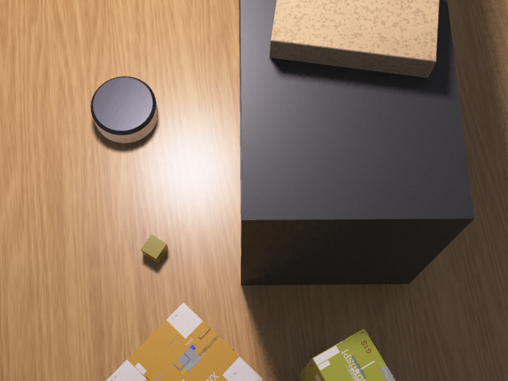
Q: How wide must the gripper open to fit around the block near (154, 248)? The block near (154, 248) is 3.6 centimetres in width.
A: 3.6 centimetres
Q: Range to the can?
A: The depth is 127.8 centimetres.
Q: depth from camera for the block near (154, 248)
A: The camera is 121 centimetres from the block near (154, 248).
